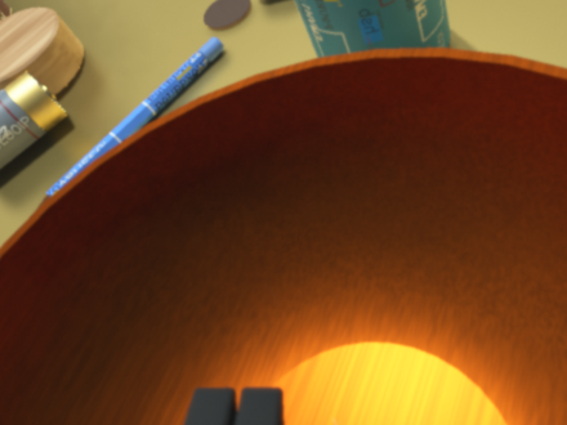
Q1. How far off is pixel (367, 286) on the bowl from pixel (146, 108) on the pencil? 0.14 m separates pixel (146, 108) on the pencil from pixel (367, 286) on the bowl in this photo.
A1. 0.14 m, as you mentioned.

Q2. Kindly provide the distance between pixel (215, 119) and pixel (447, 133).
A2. I get 0.063 m.

